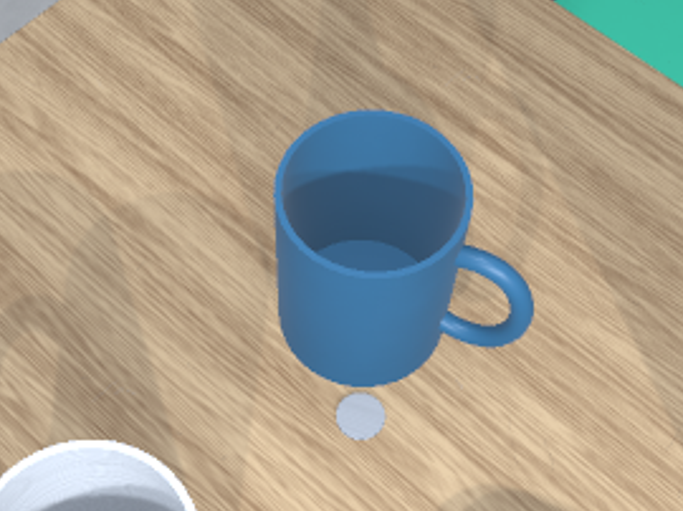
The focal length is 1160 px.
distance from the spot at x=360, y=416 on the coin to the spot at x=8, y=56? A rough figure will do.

My estimate is 28 cm.

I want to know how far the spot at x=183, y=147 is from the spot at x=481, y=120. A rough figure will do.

That's roughly 16 cm.

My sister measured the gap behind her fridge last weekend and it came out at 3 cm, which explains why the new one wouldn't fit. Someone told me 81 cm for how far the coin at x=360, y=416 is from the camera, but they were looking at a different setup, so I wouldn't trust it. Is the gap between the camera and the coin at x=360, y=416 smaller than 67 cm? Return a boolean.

True

